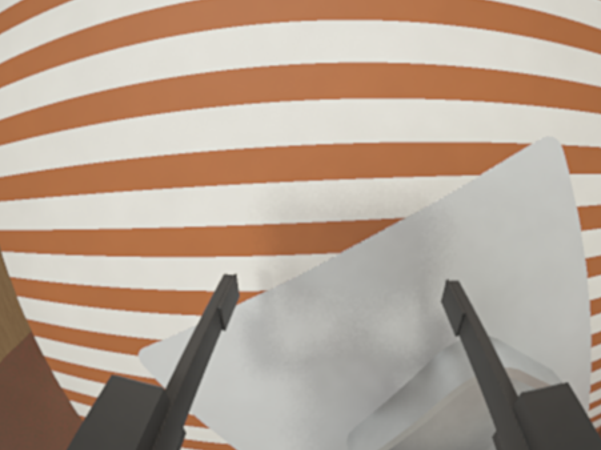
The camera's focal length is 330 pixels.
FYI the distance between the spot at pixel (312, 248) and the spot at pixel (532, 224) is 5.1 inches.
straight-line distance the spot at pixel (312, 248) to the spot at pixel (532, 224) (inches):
5.1
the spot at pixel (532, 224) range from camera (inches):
6.3
